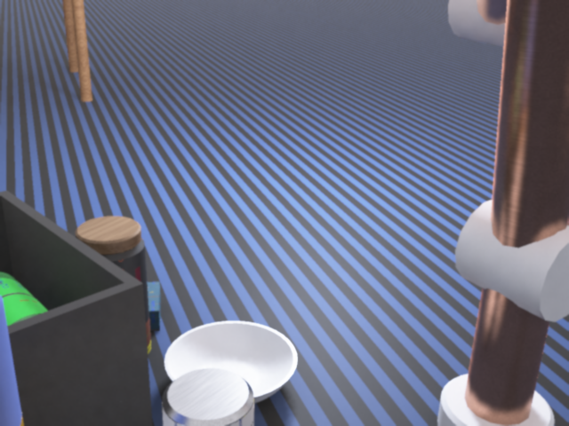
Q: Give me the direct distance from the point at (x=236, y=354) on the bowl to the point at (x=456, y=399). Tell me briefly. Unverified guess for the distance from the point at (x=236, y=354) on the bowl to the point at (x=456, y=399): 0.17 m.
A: Somewhere around 0.235 m.
